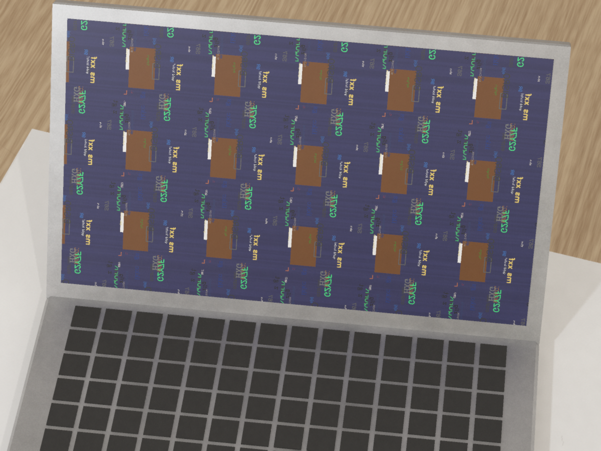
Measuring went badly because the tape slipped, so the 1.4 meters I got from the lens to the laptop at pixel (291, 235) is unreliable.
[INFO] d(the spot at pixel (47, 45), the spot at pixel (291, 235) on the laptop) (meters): 1.66
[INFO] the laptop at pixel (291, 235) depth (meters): 1.3
